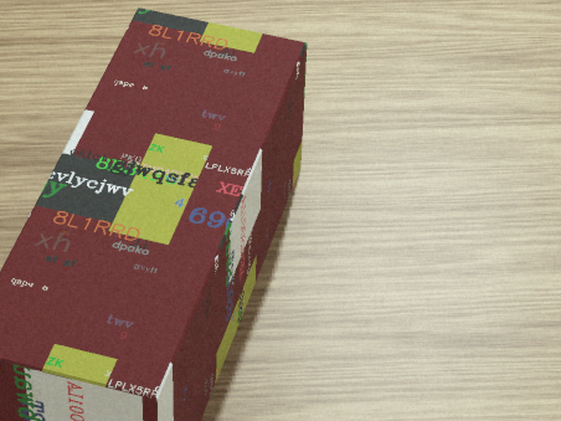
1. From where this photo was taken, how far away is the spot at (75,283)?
70 centimetres
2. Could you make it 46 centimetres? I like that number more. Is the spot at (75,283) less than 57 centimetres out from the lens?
no
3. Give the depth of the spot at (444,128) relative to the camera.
86 centimetres
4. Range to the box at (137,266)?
70 centimetres
